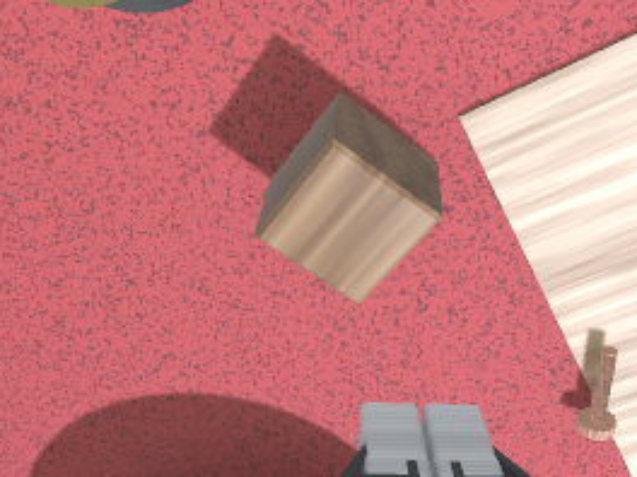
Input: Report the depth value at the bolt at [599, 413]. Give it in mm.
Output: Maybe 301 mm.
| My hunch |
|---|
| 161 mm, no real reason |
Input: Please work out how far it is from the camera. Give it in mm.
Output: It's about 301 mm away.
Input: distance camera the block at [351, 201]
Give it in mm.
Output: It's 233 mm away.
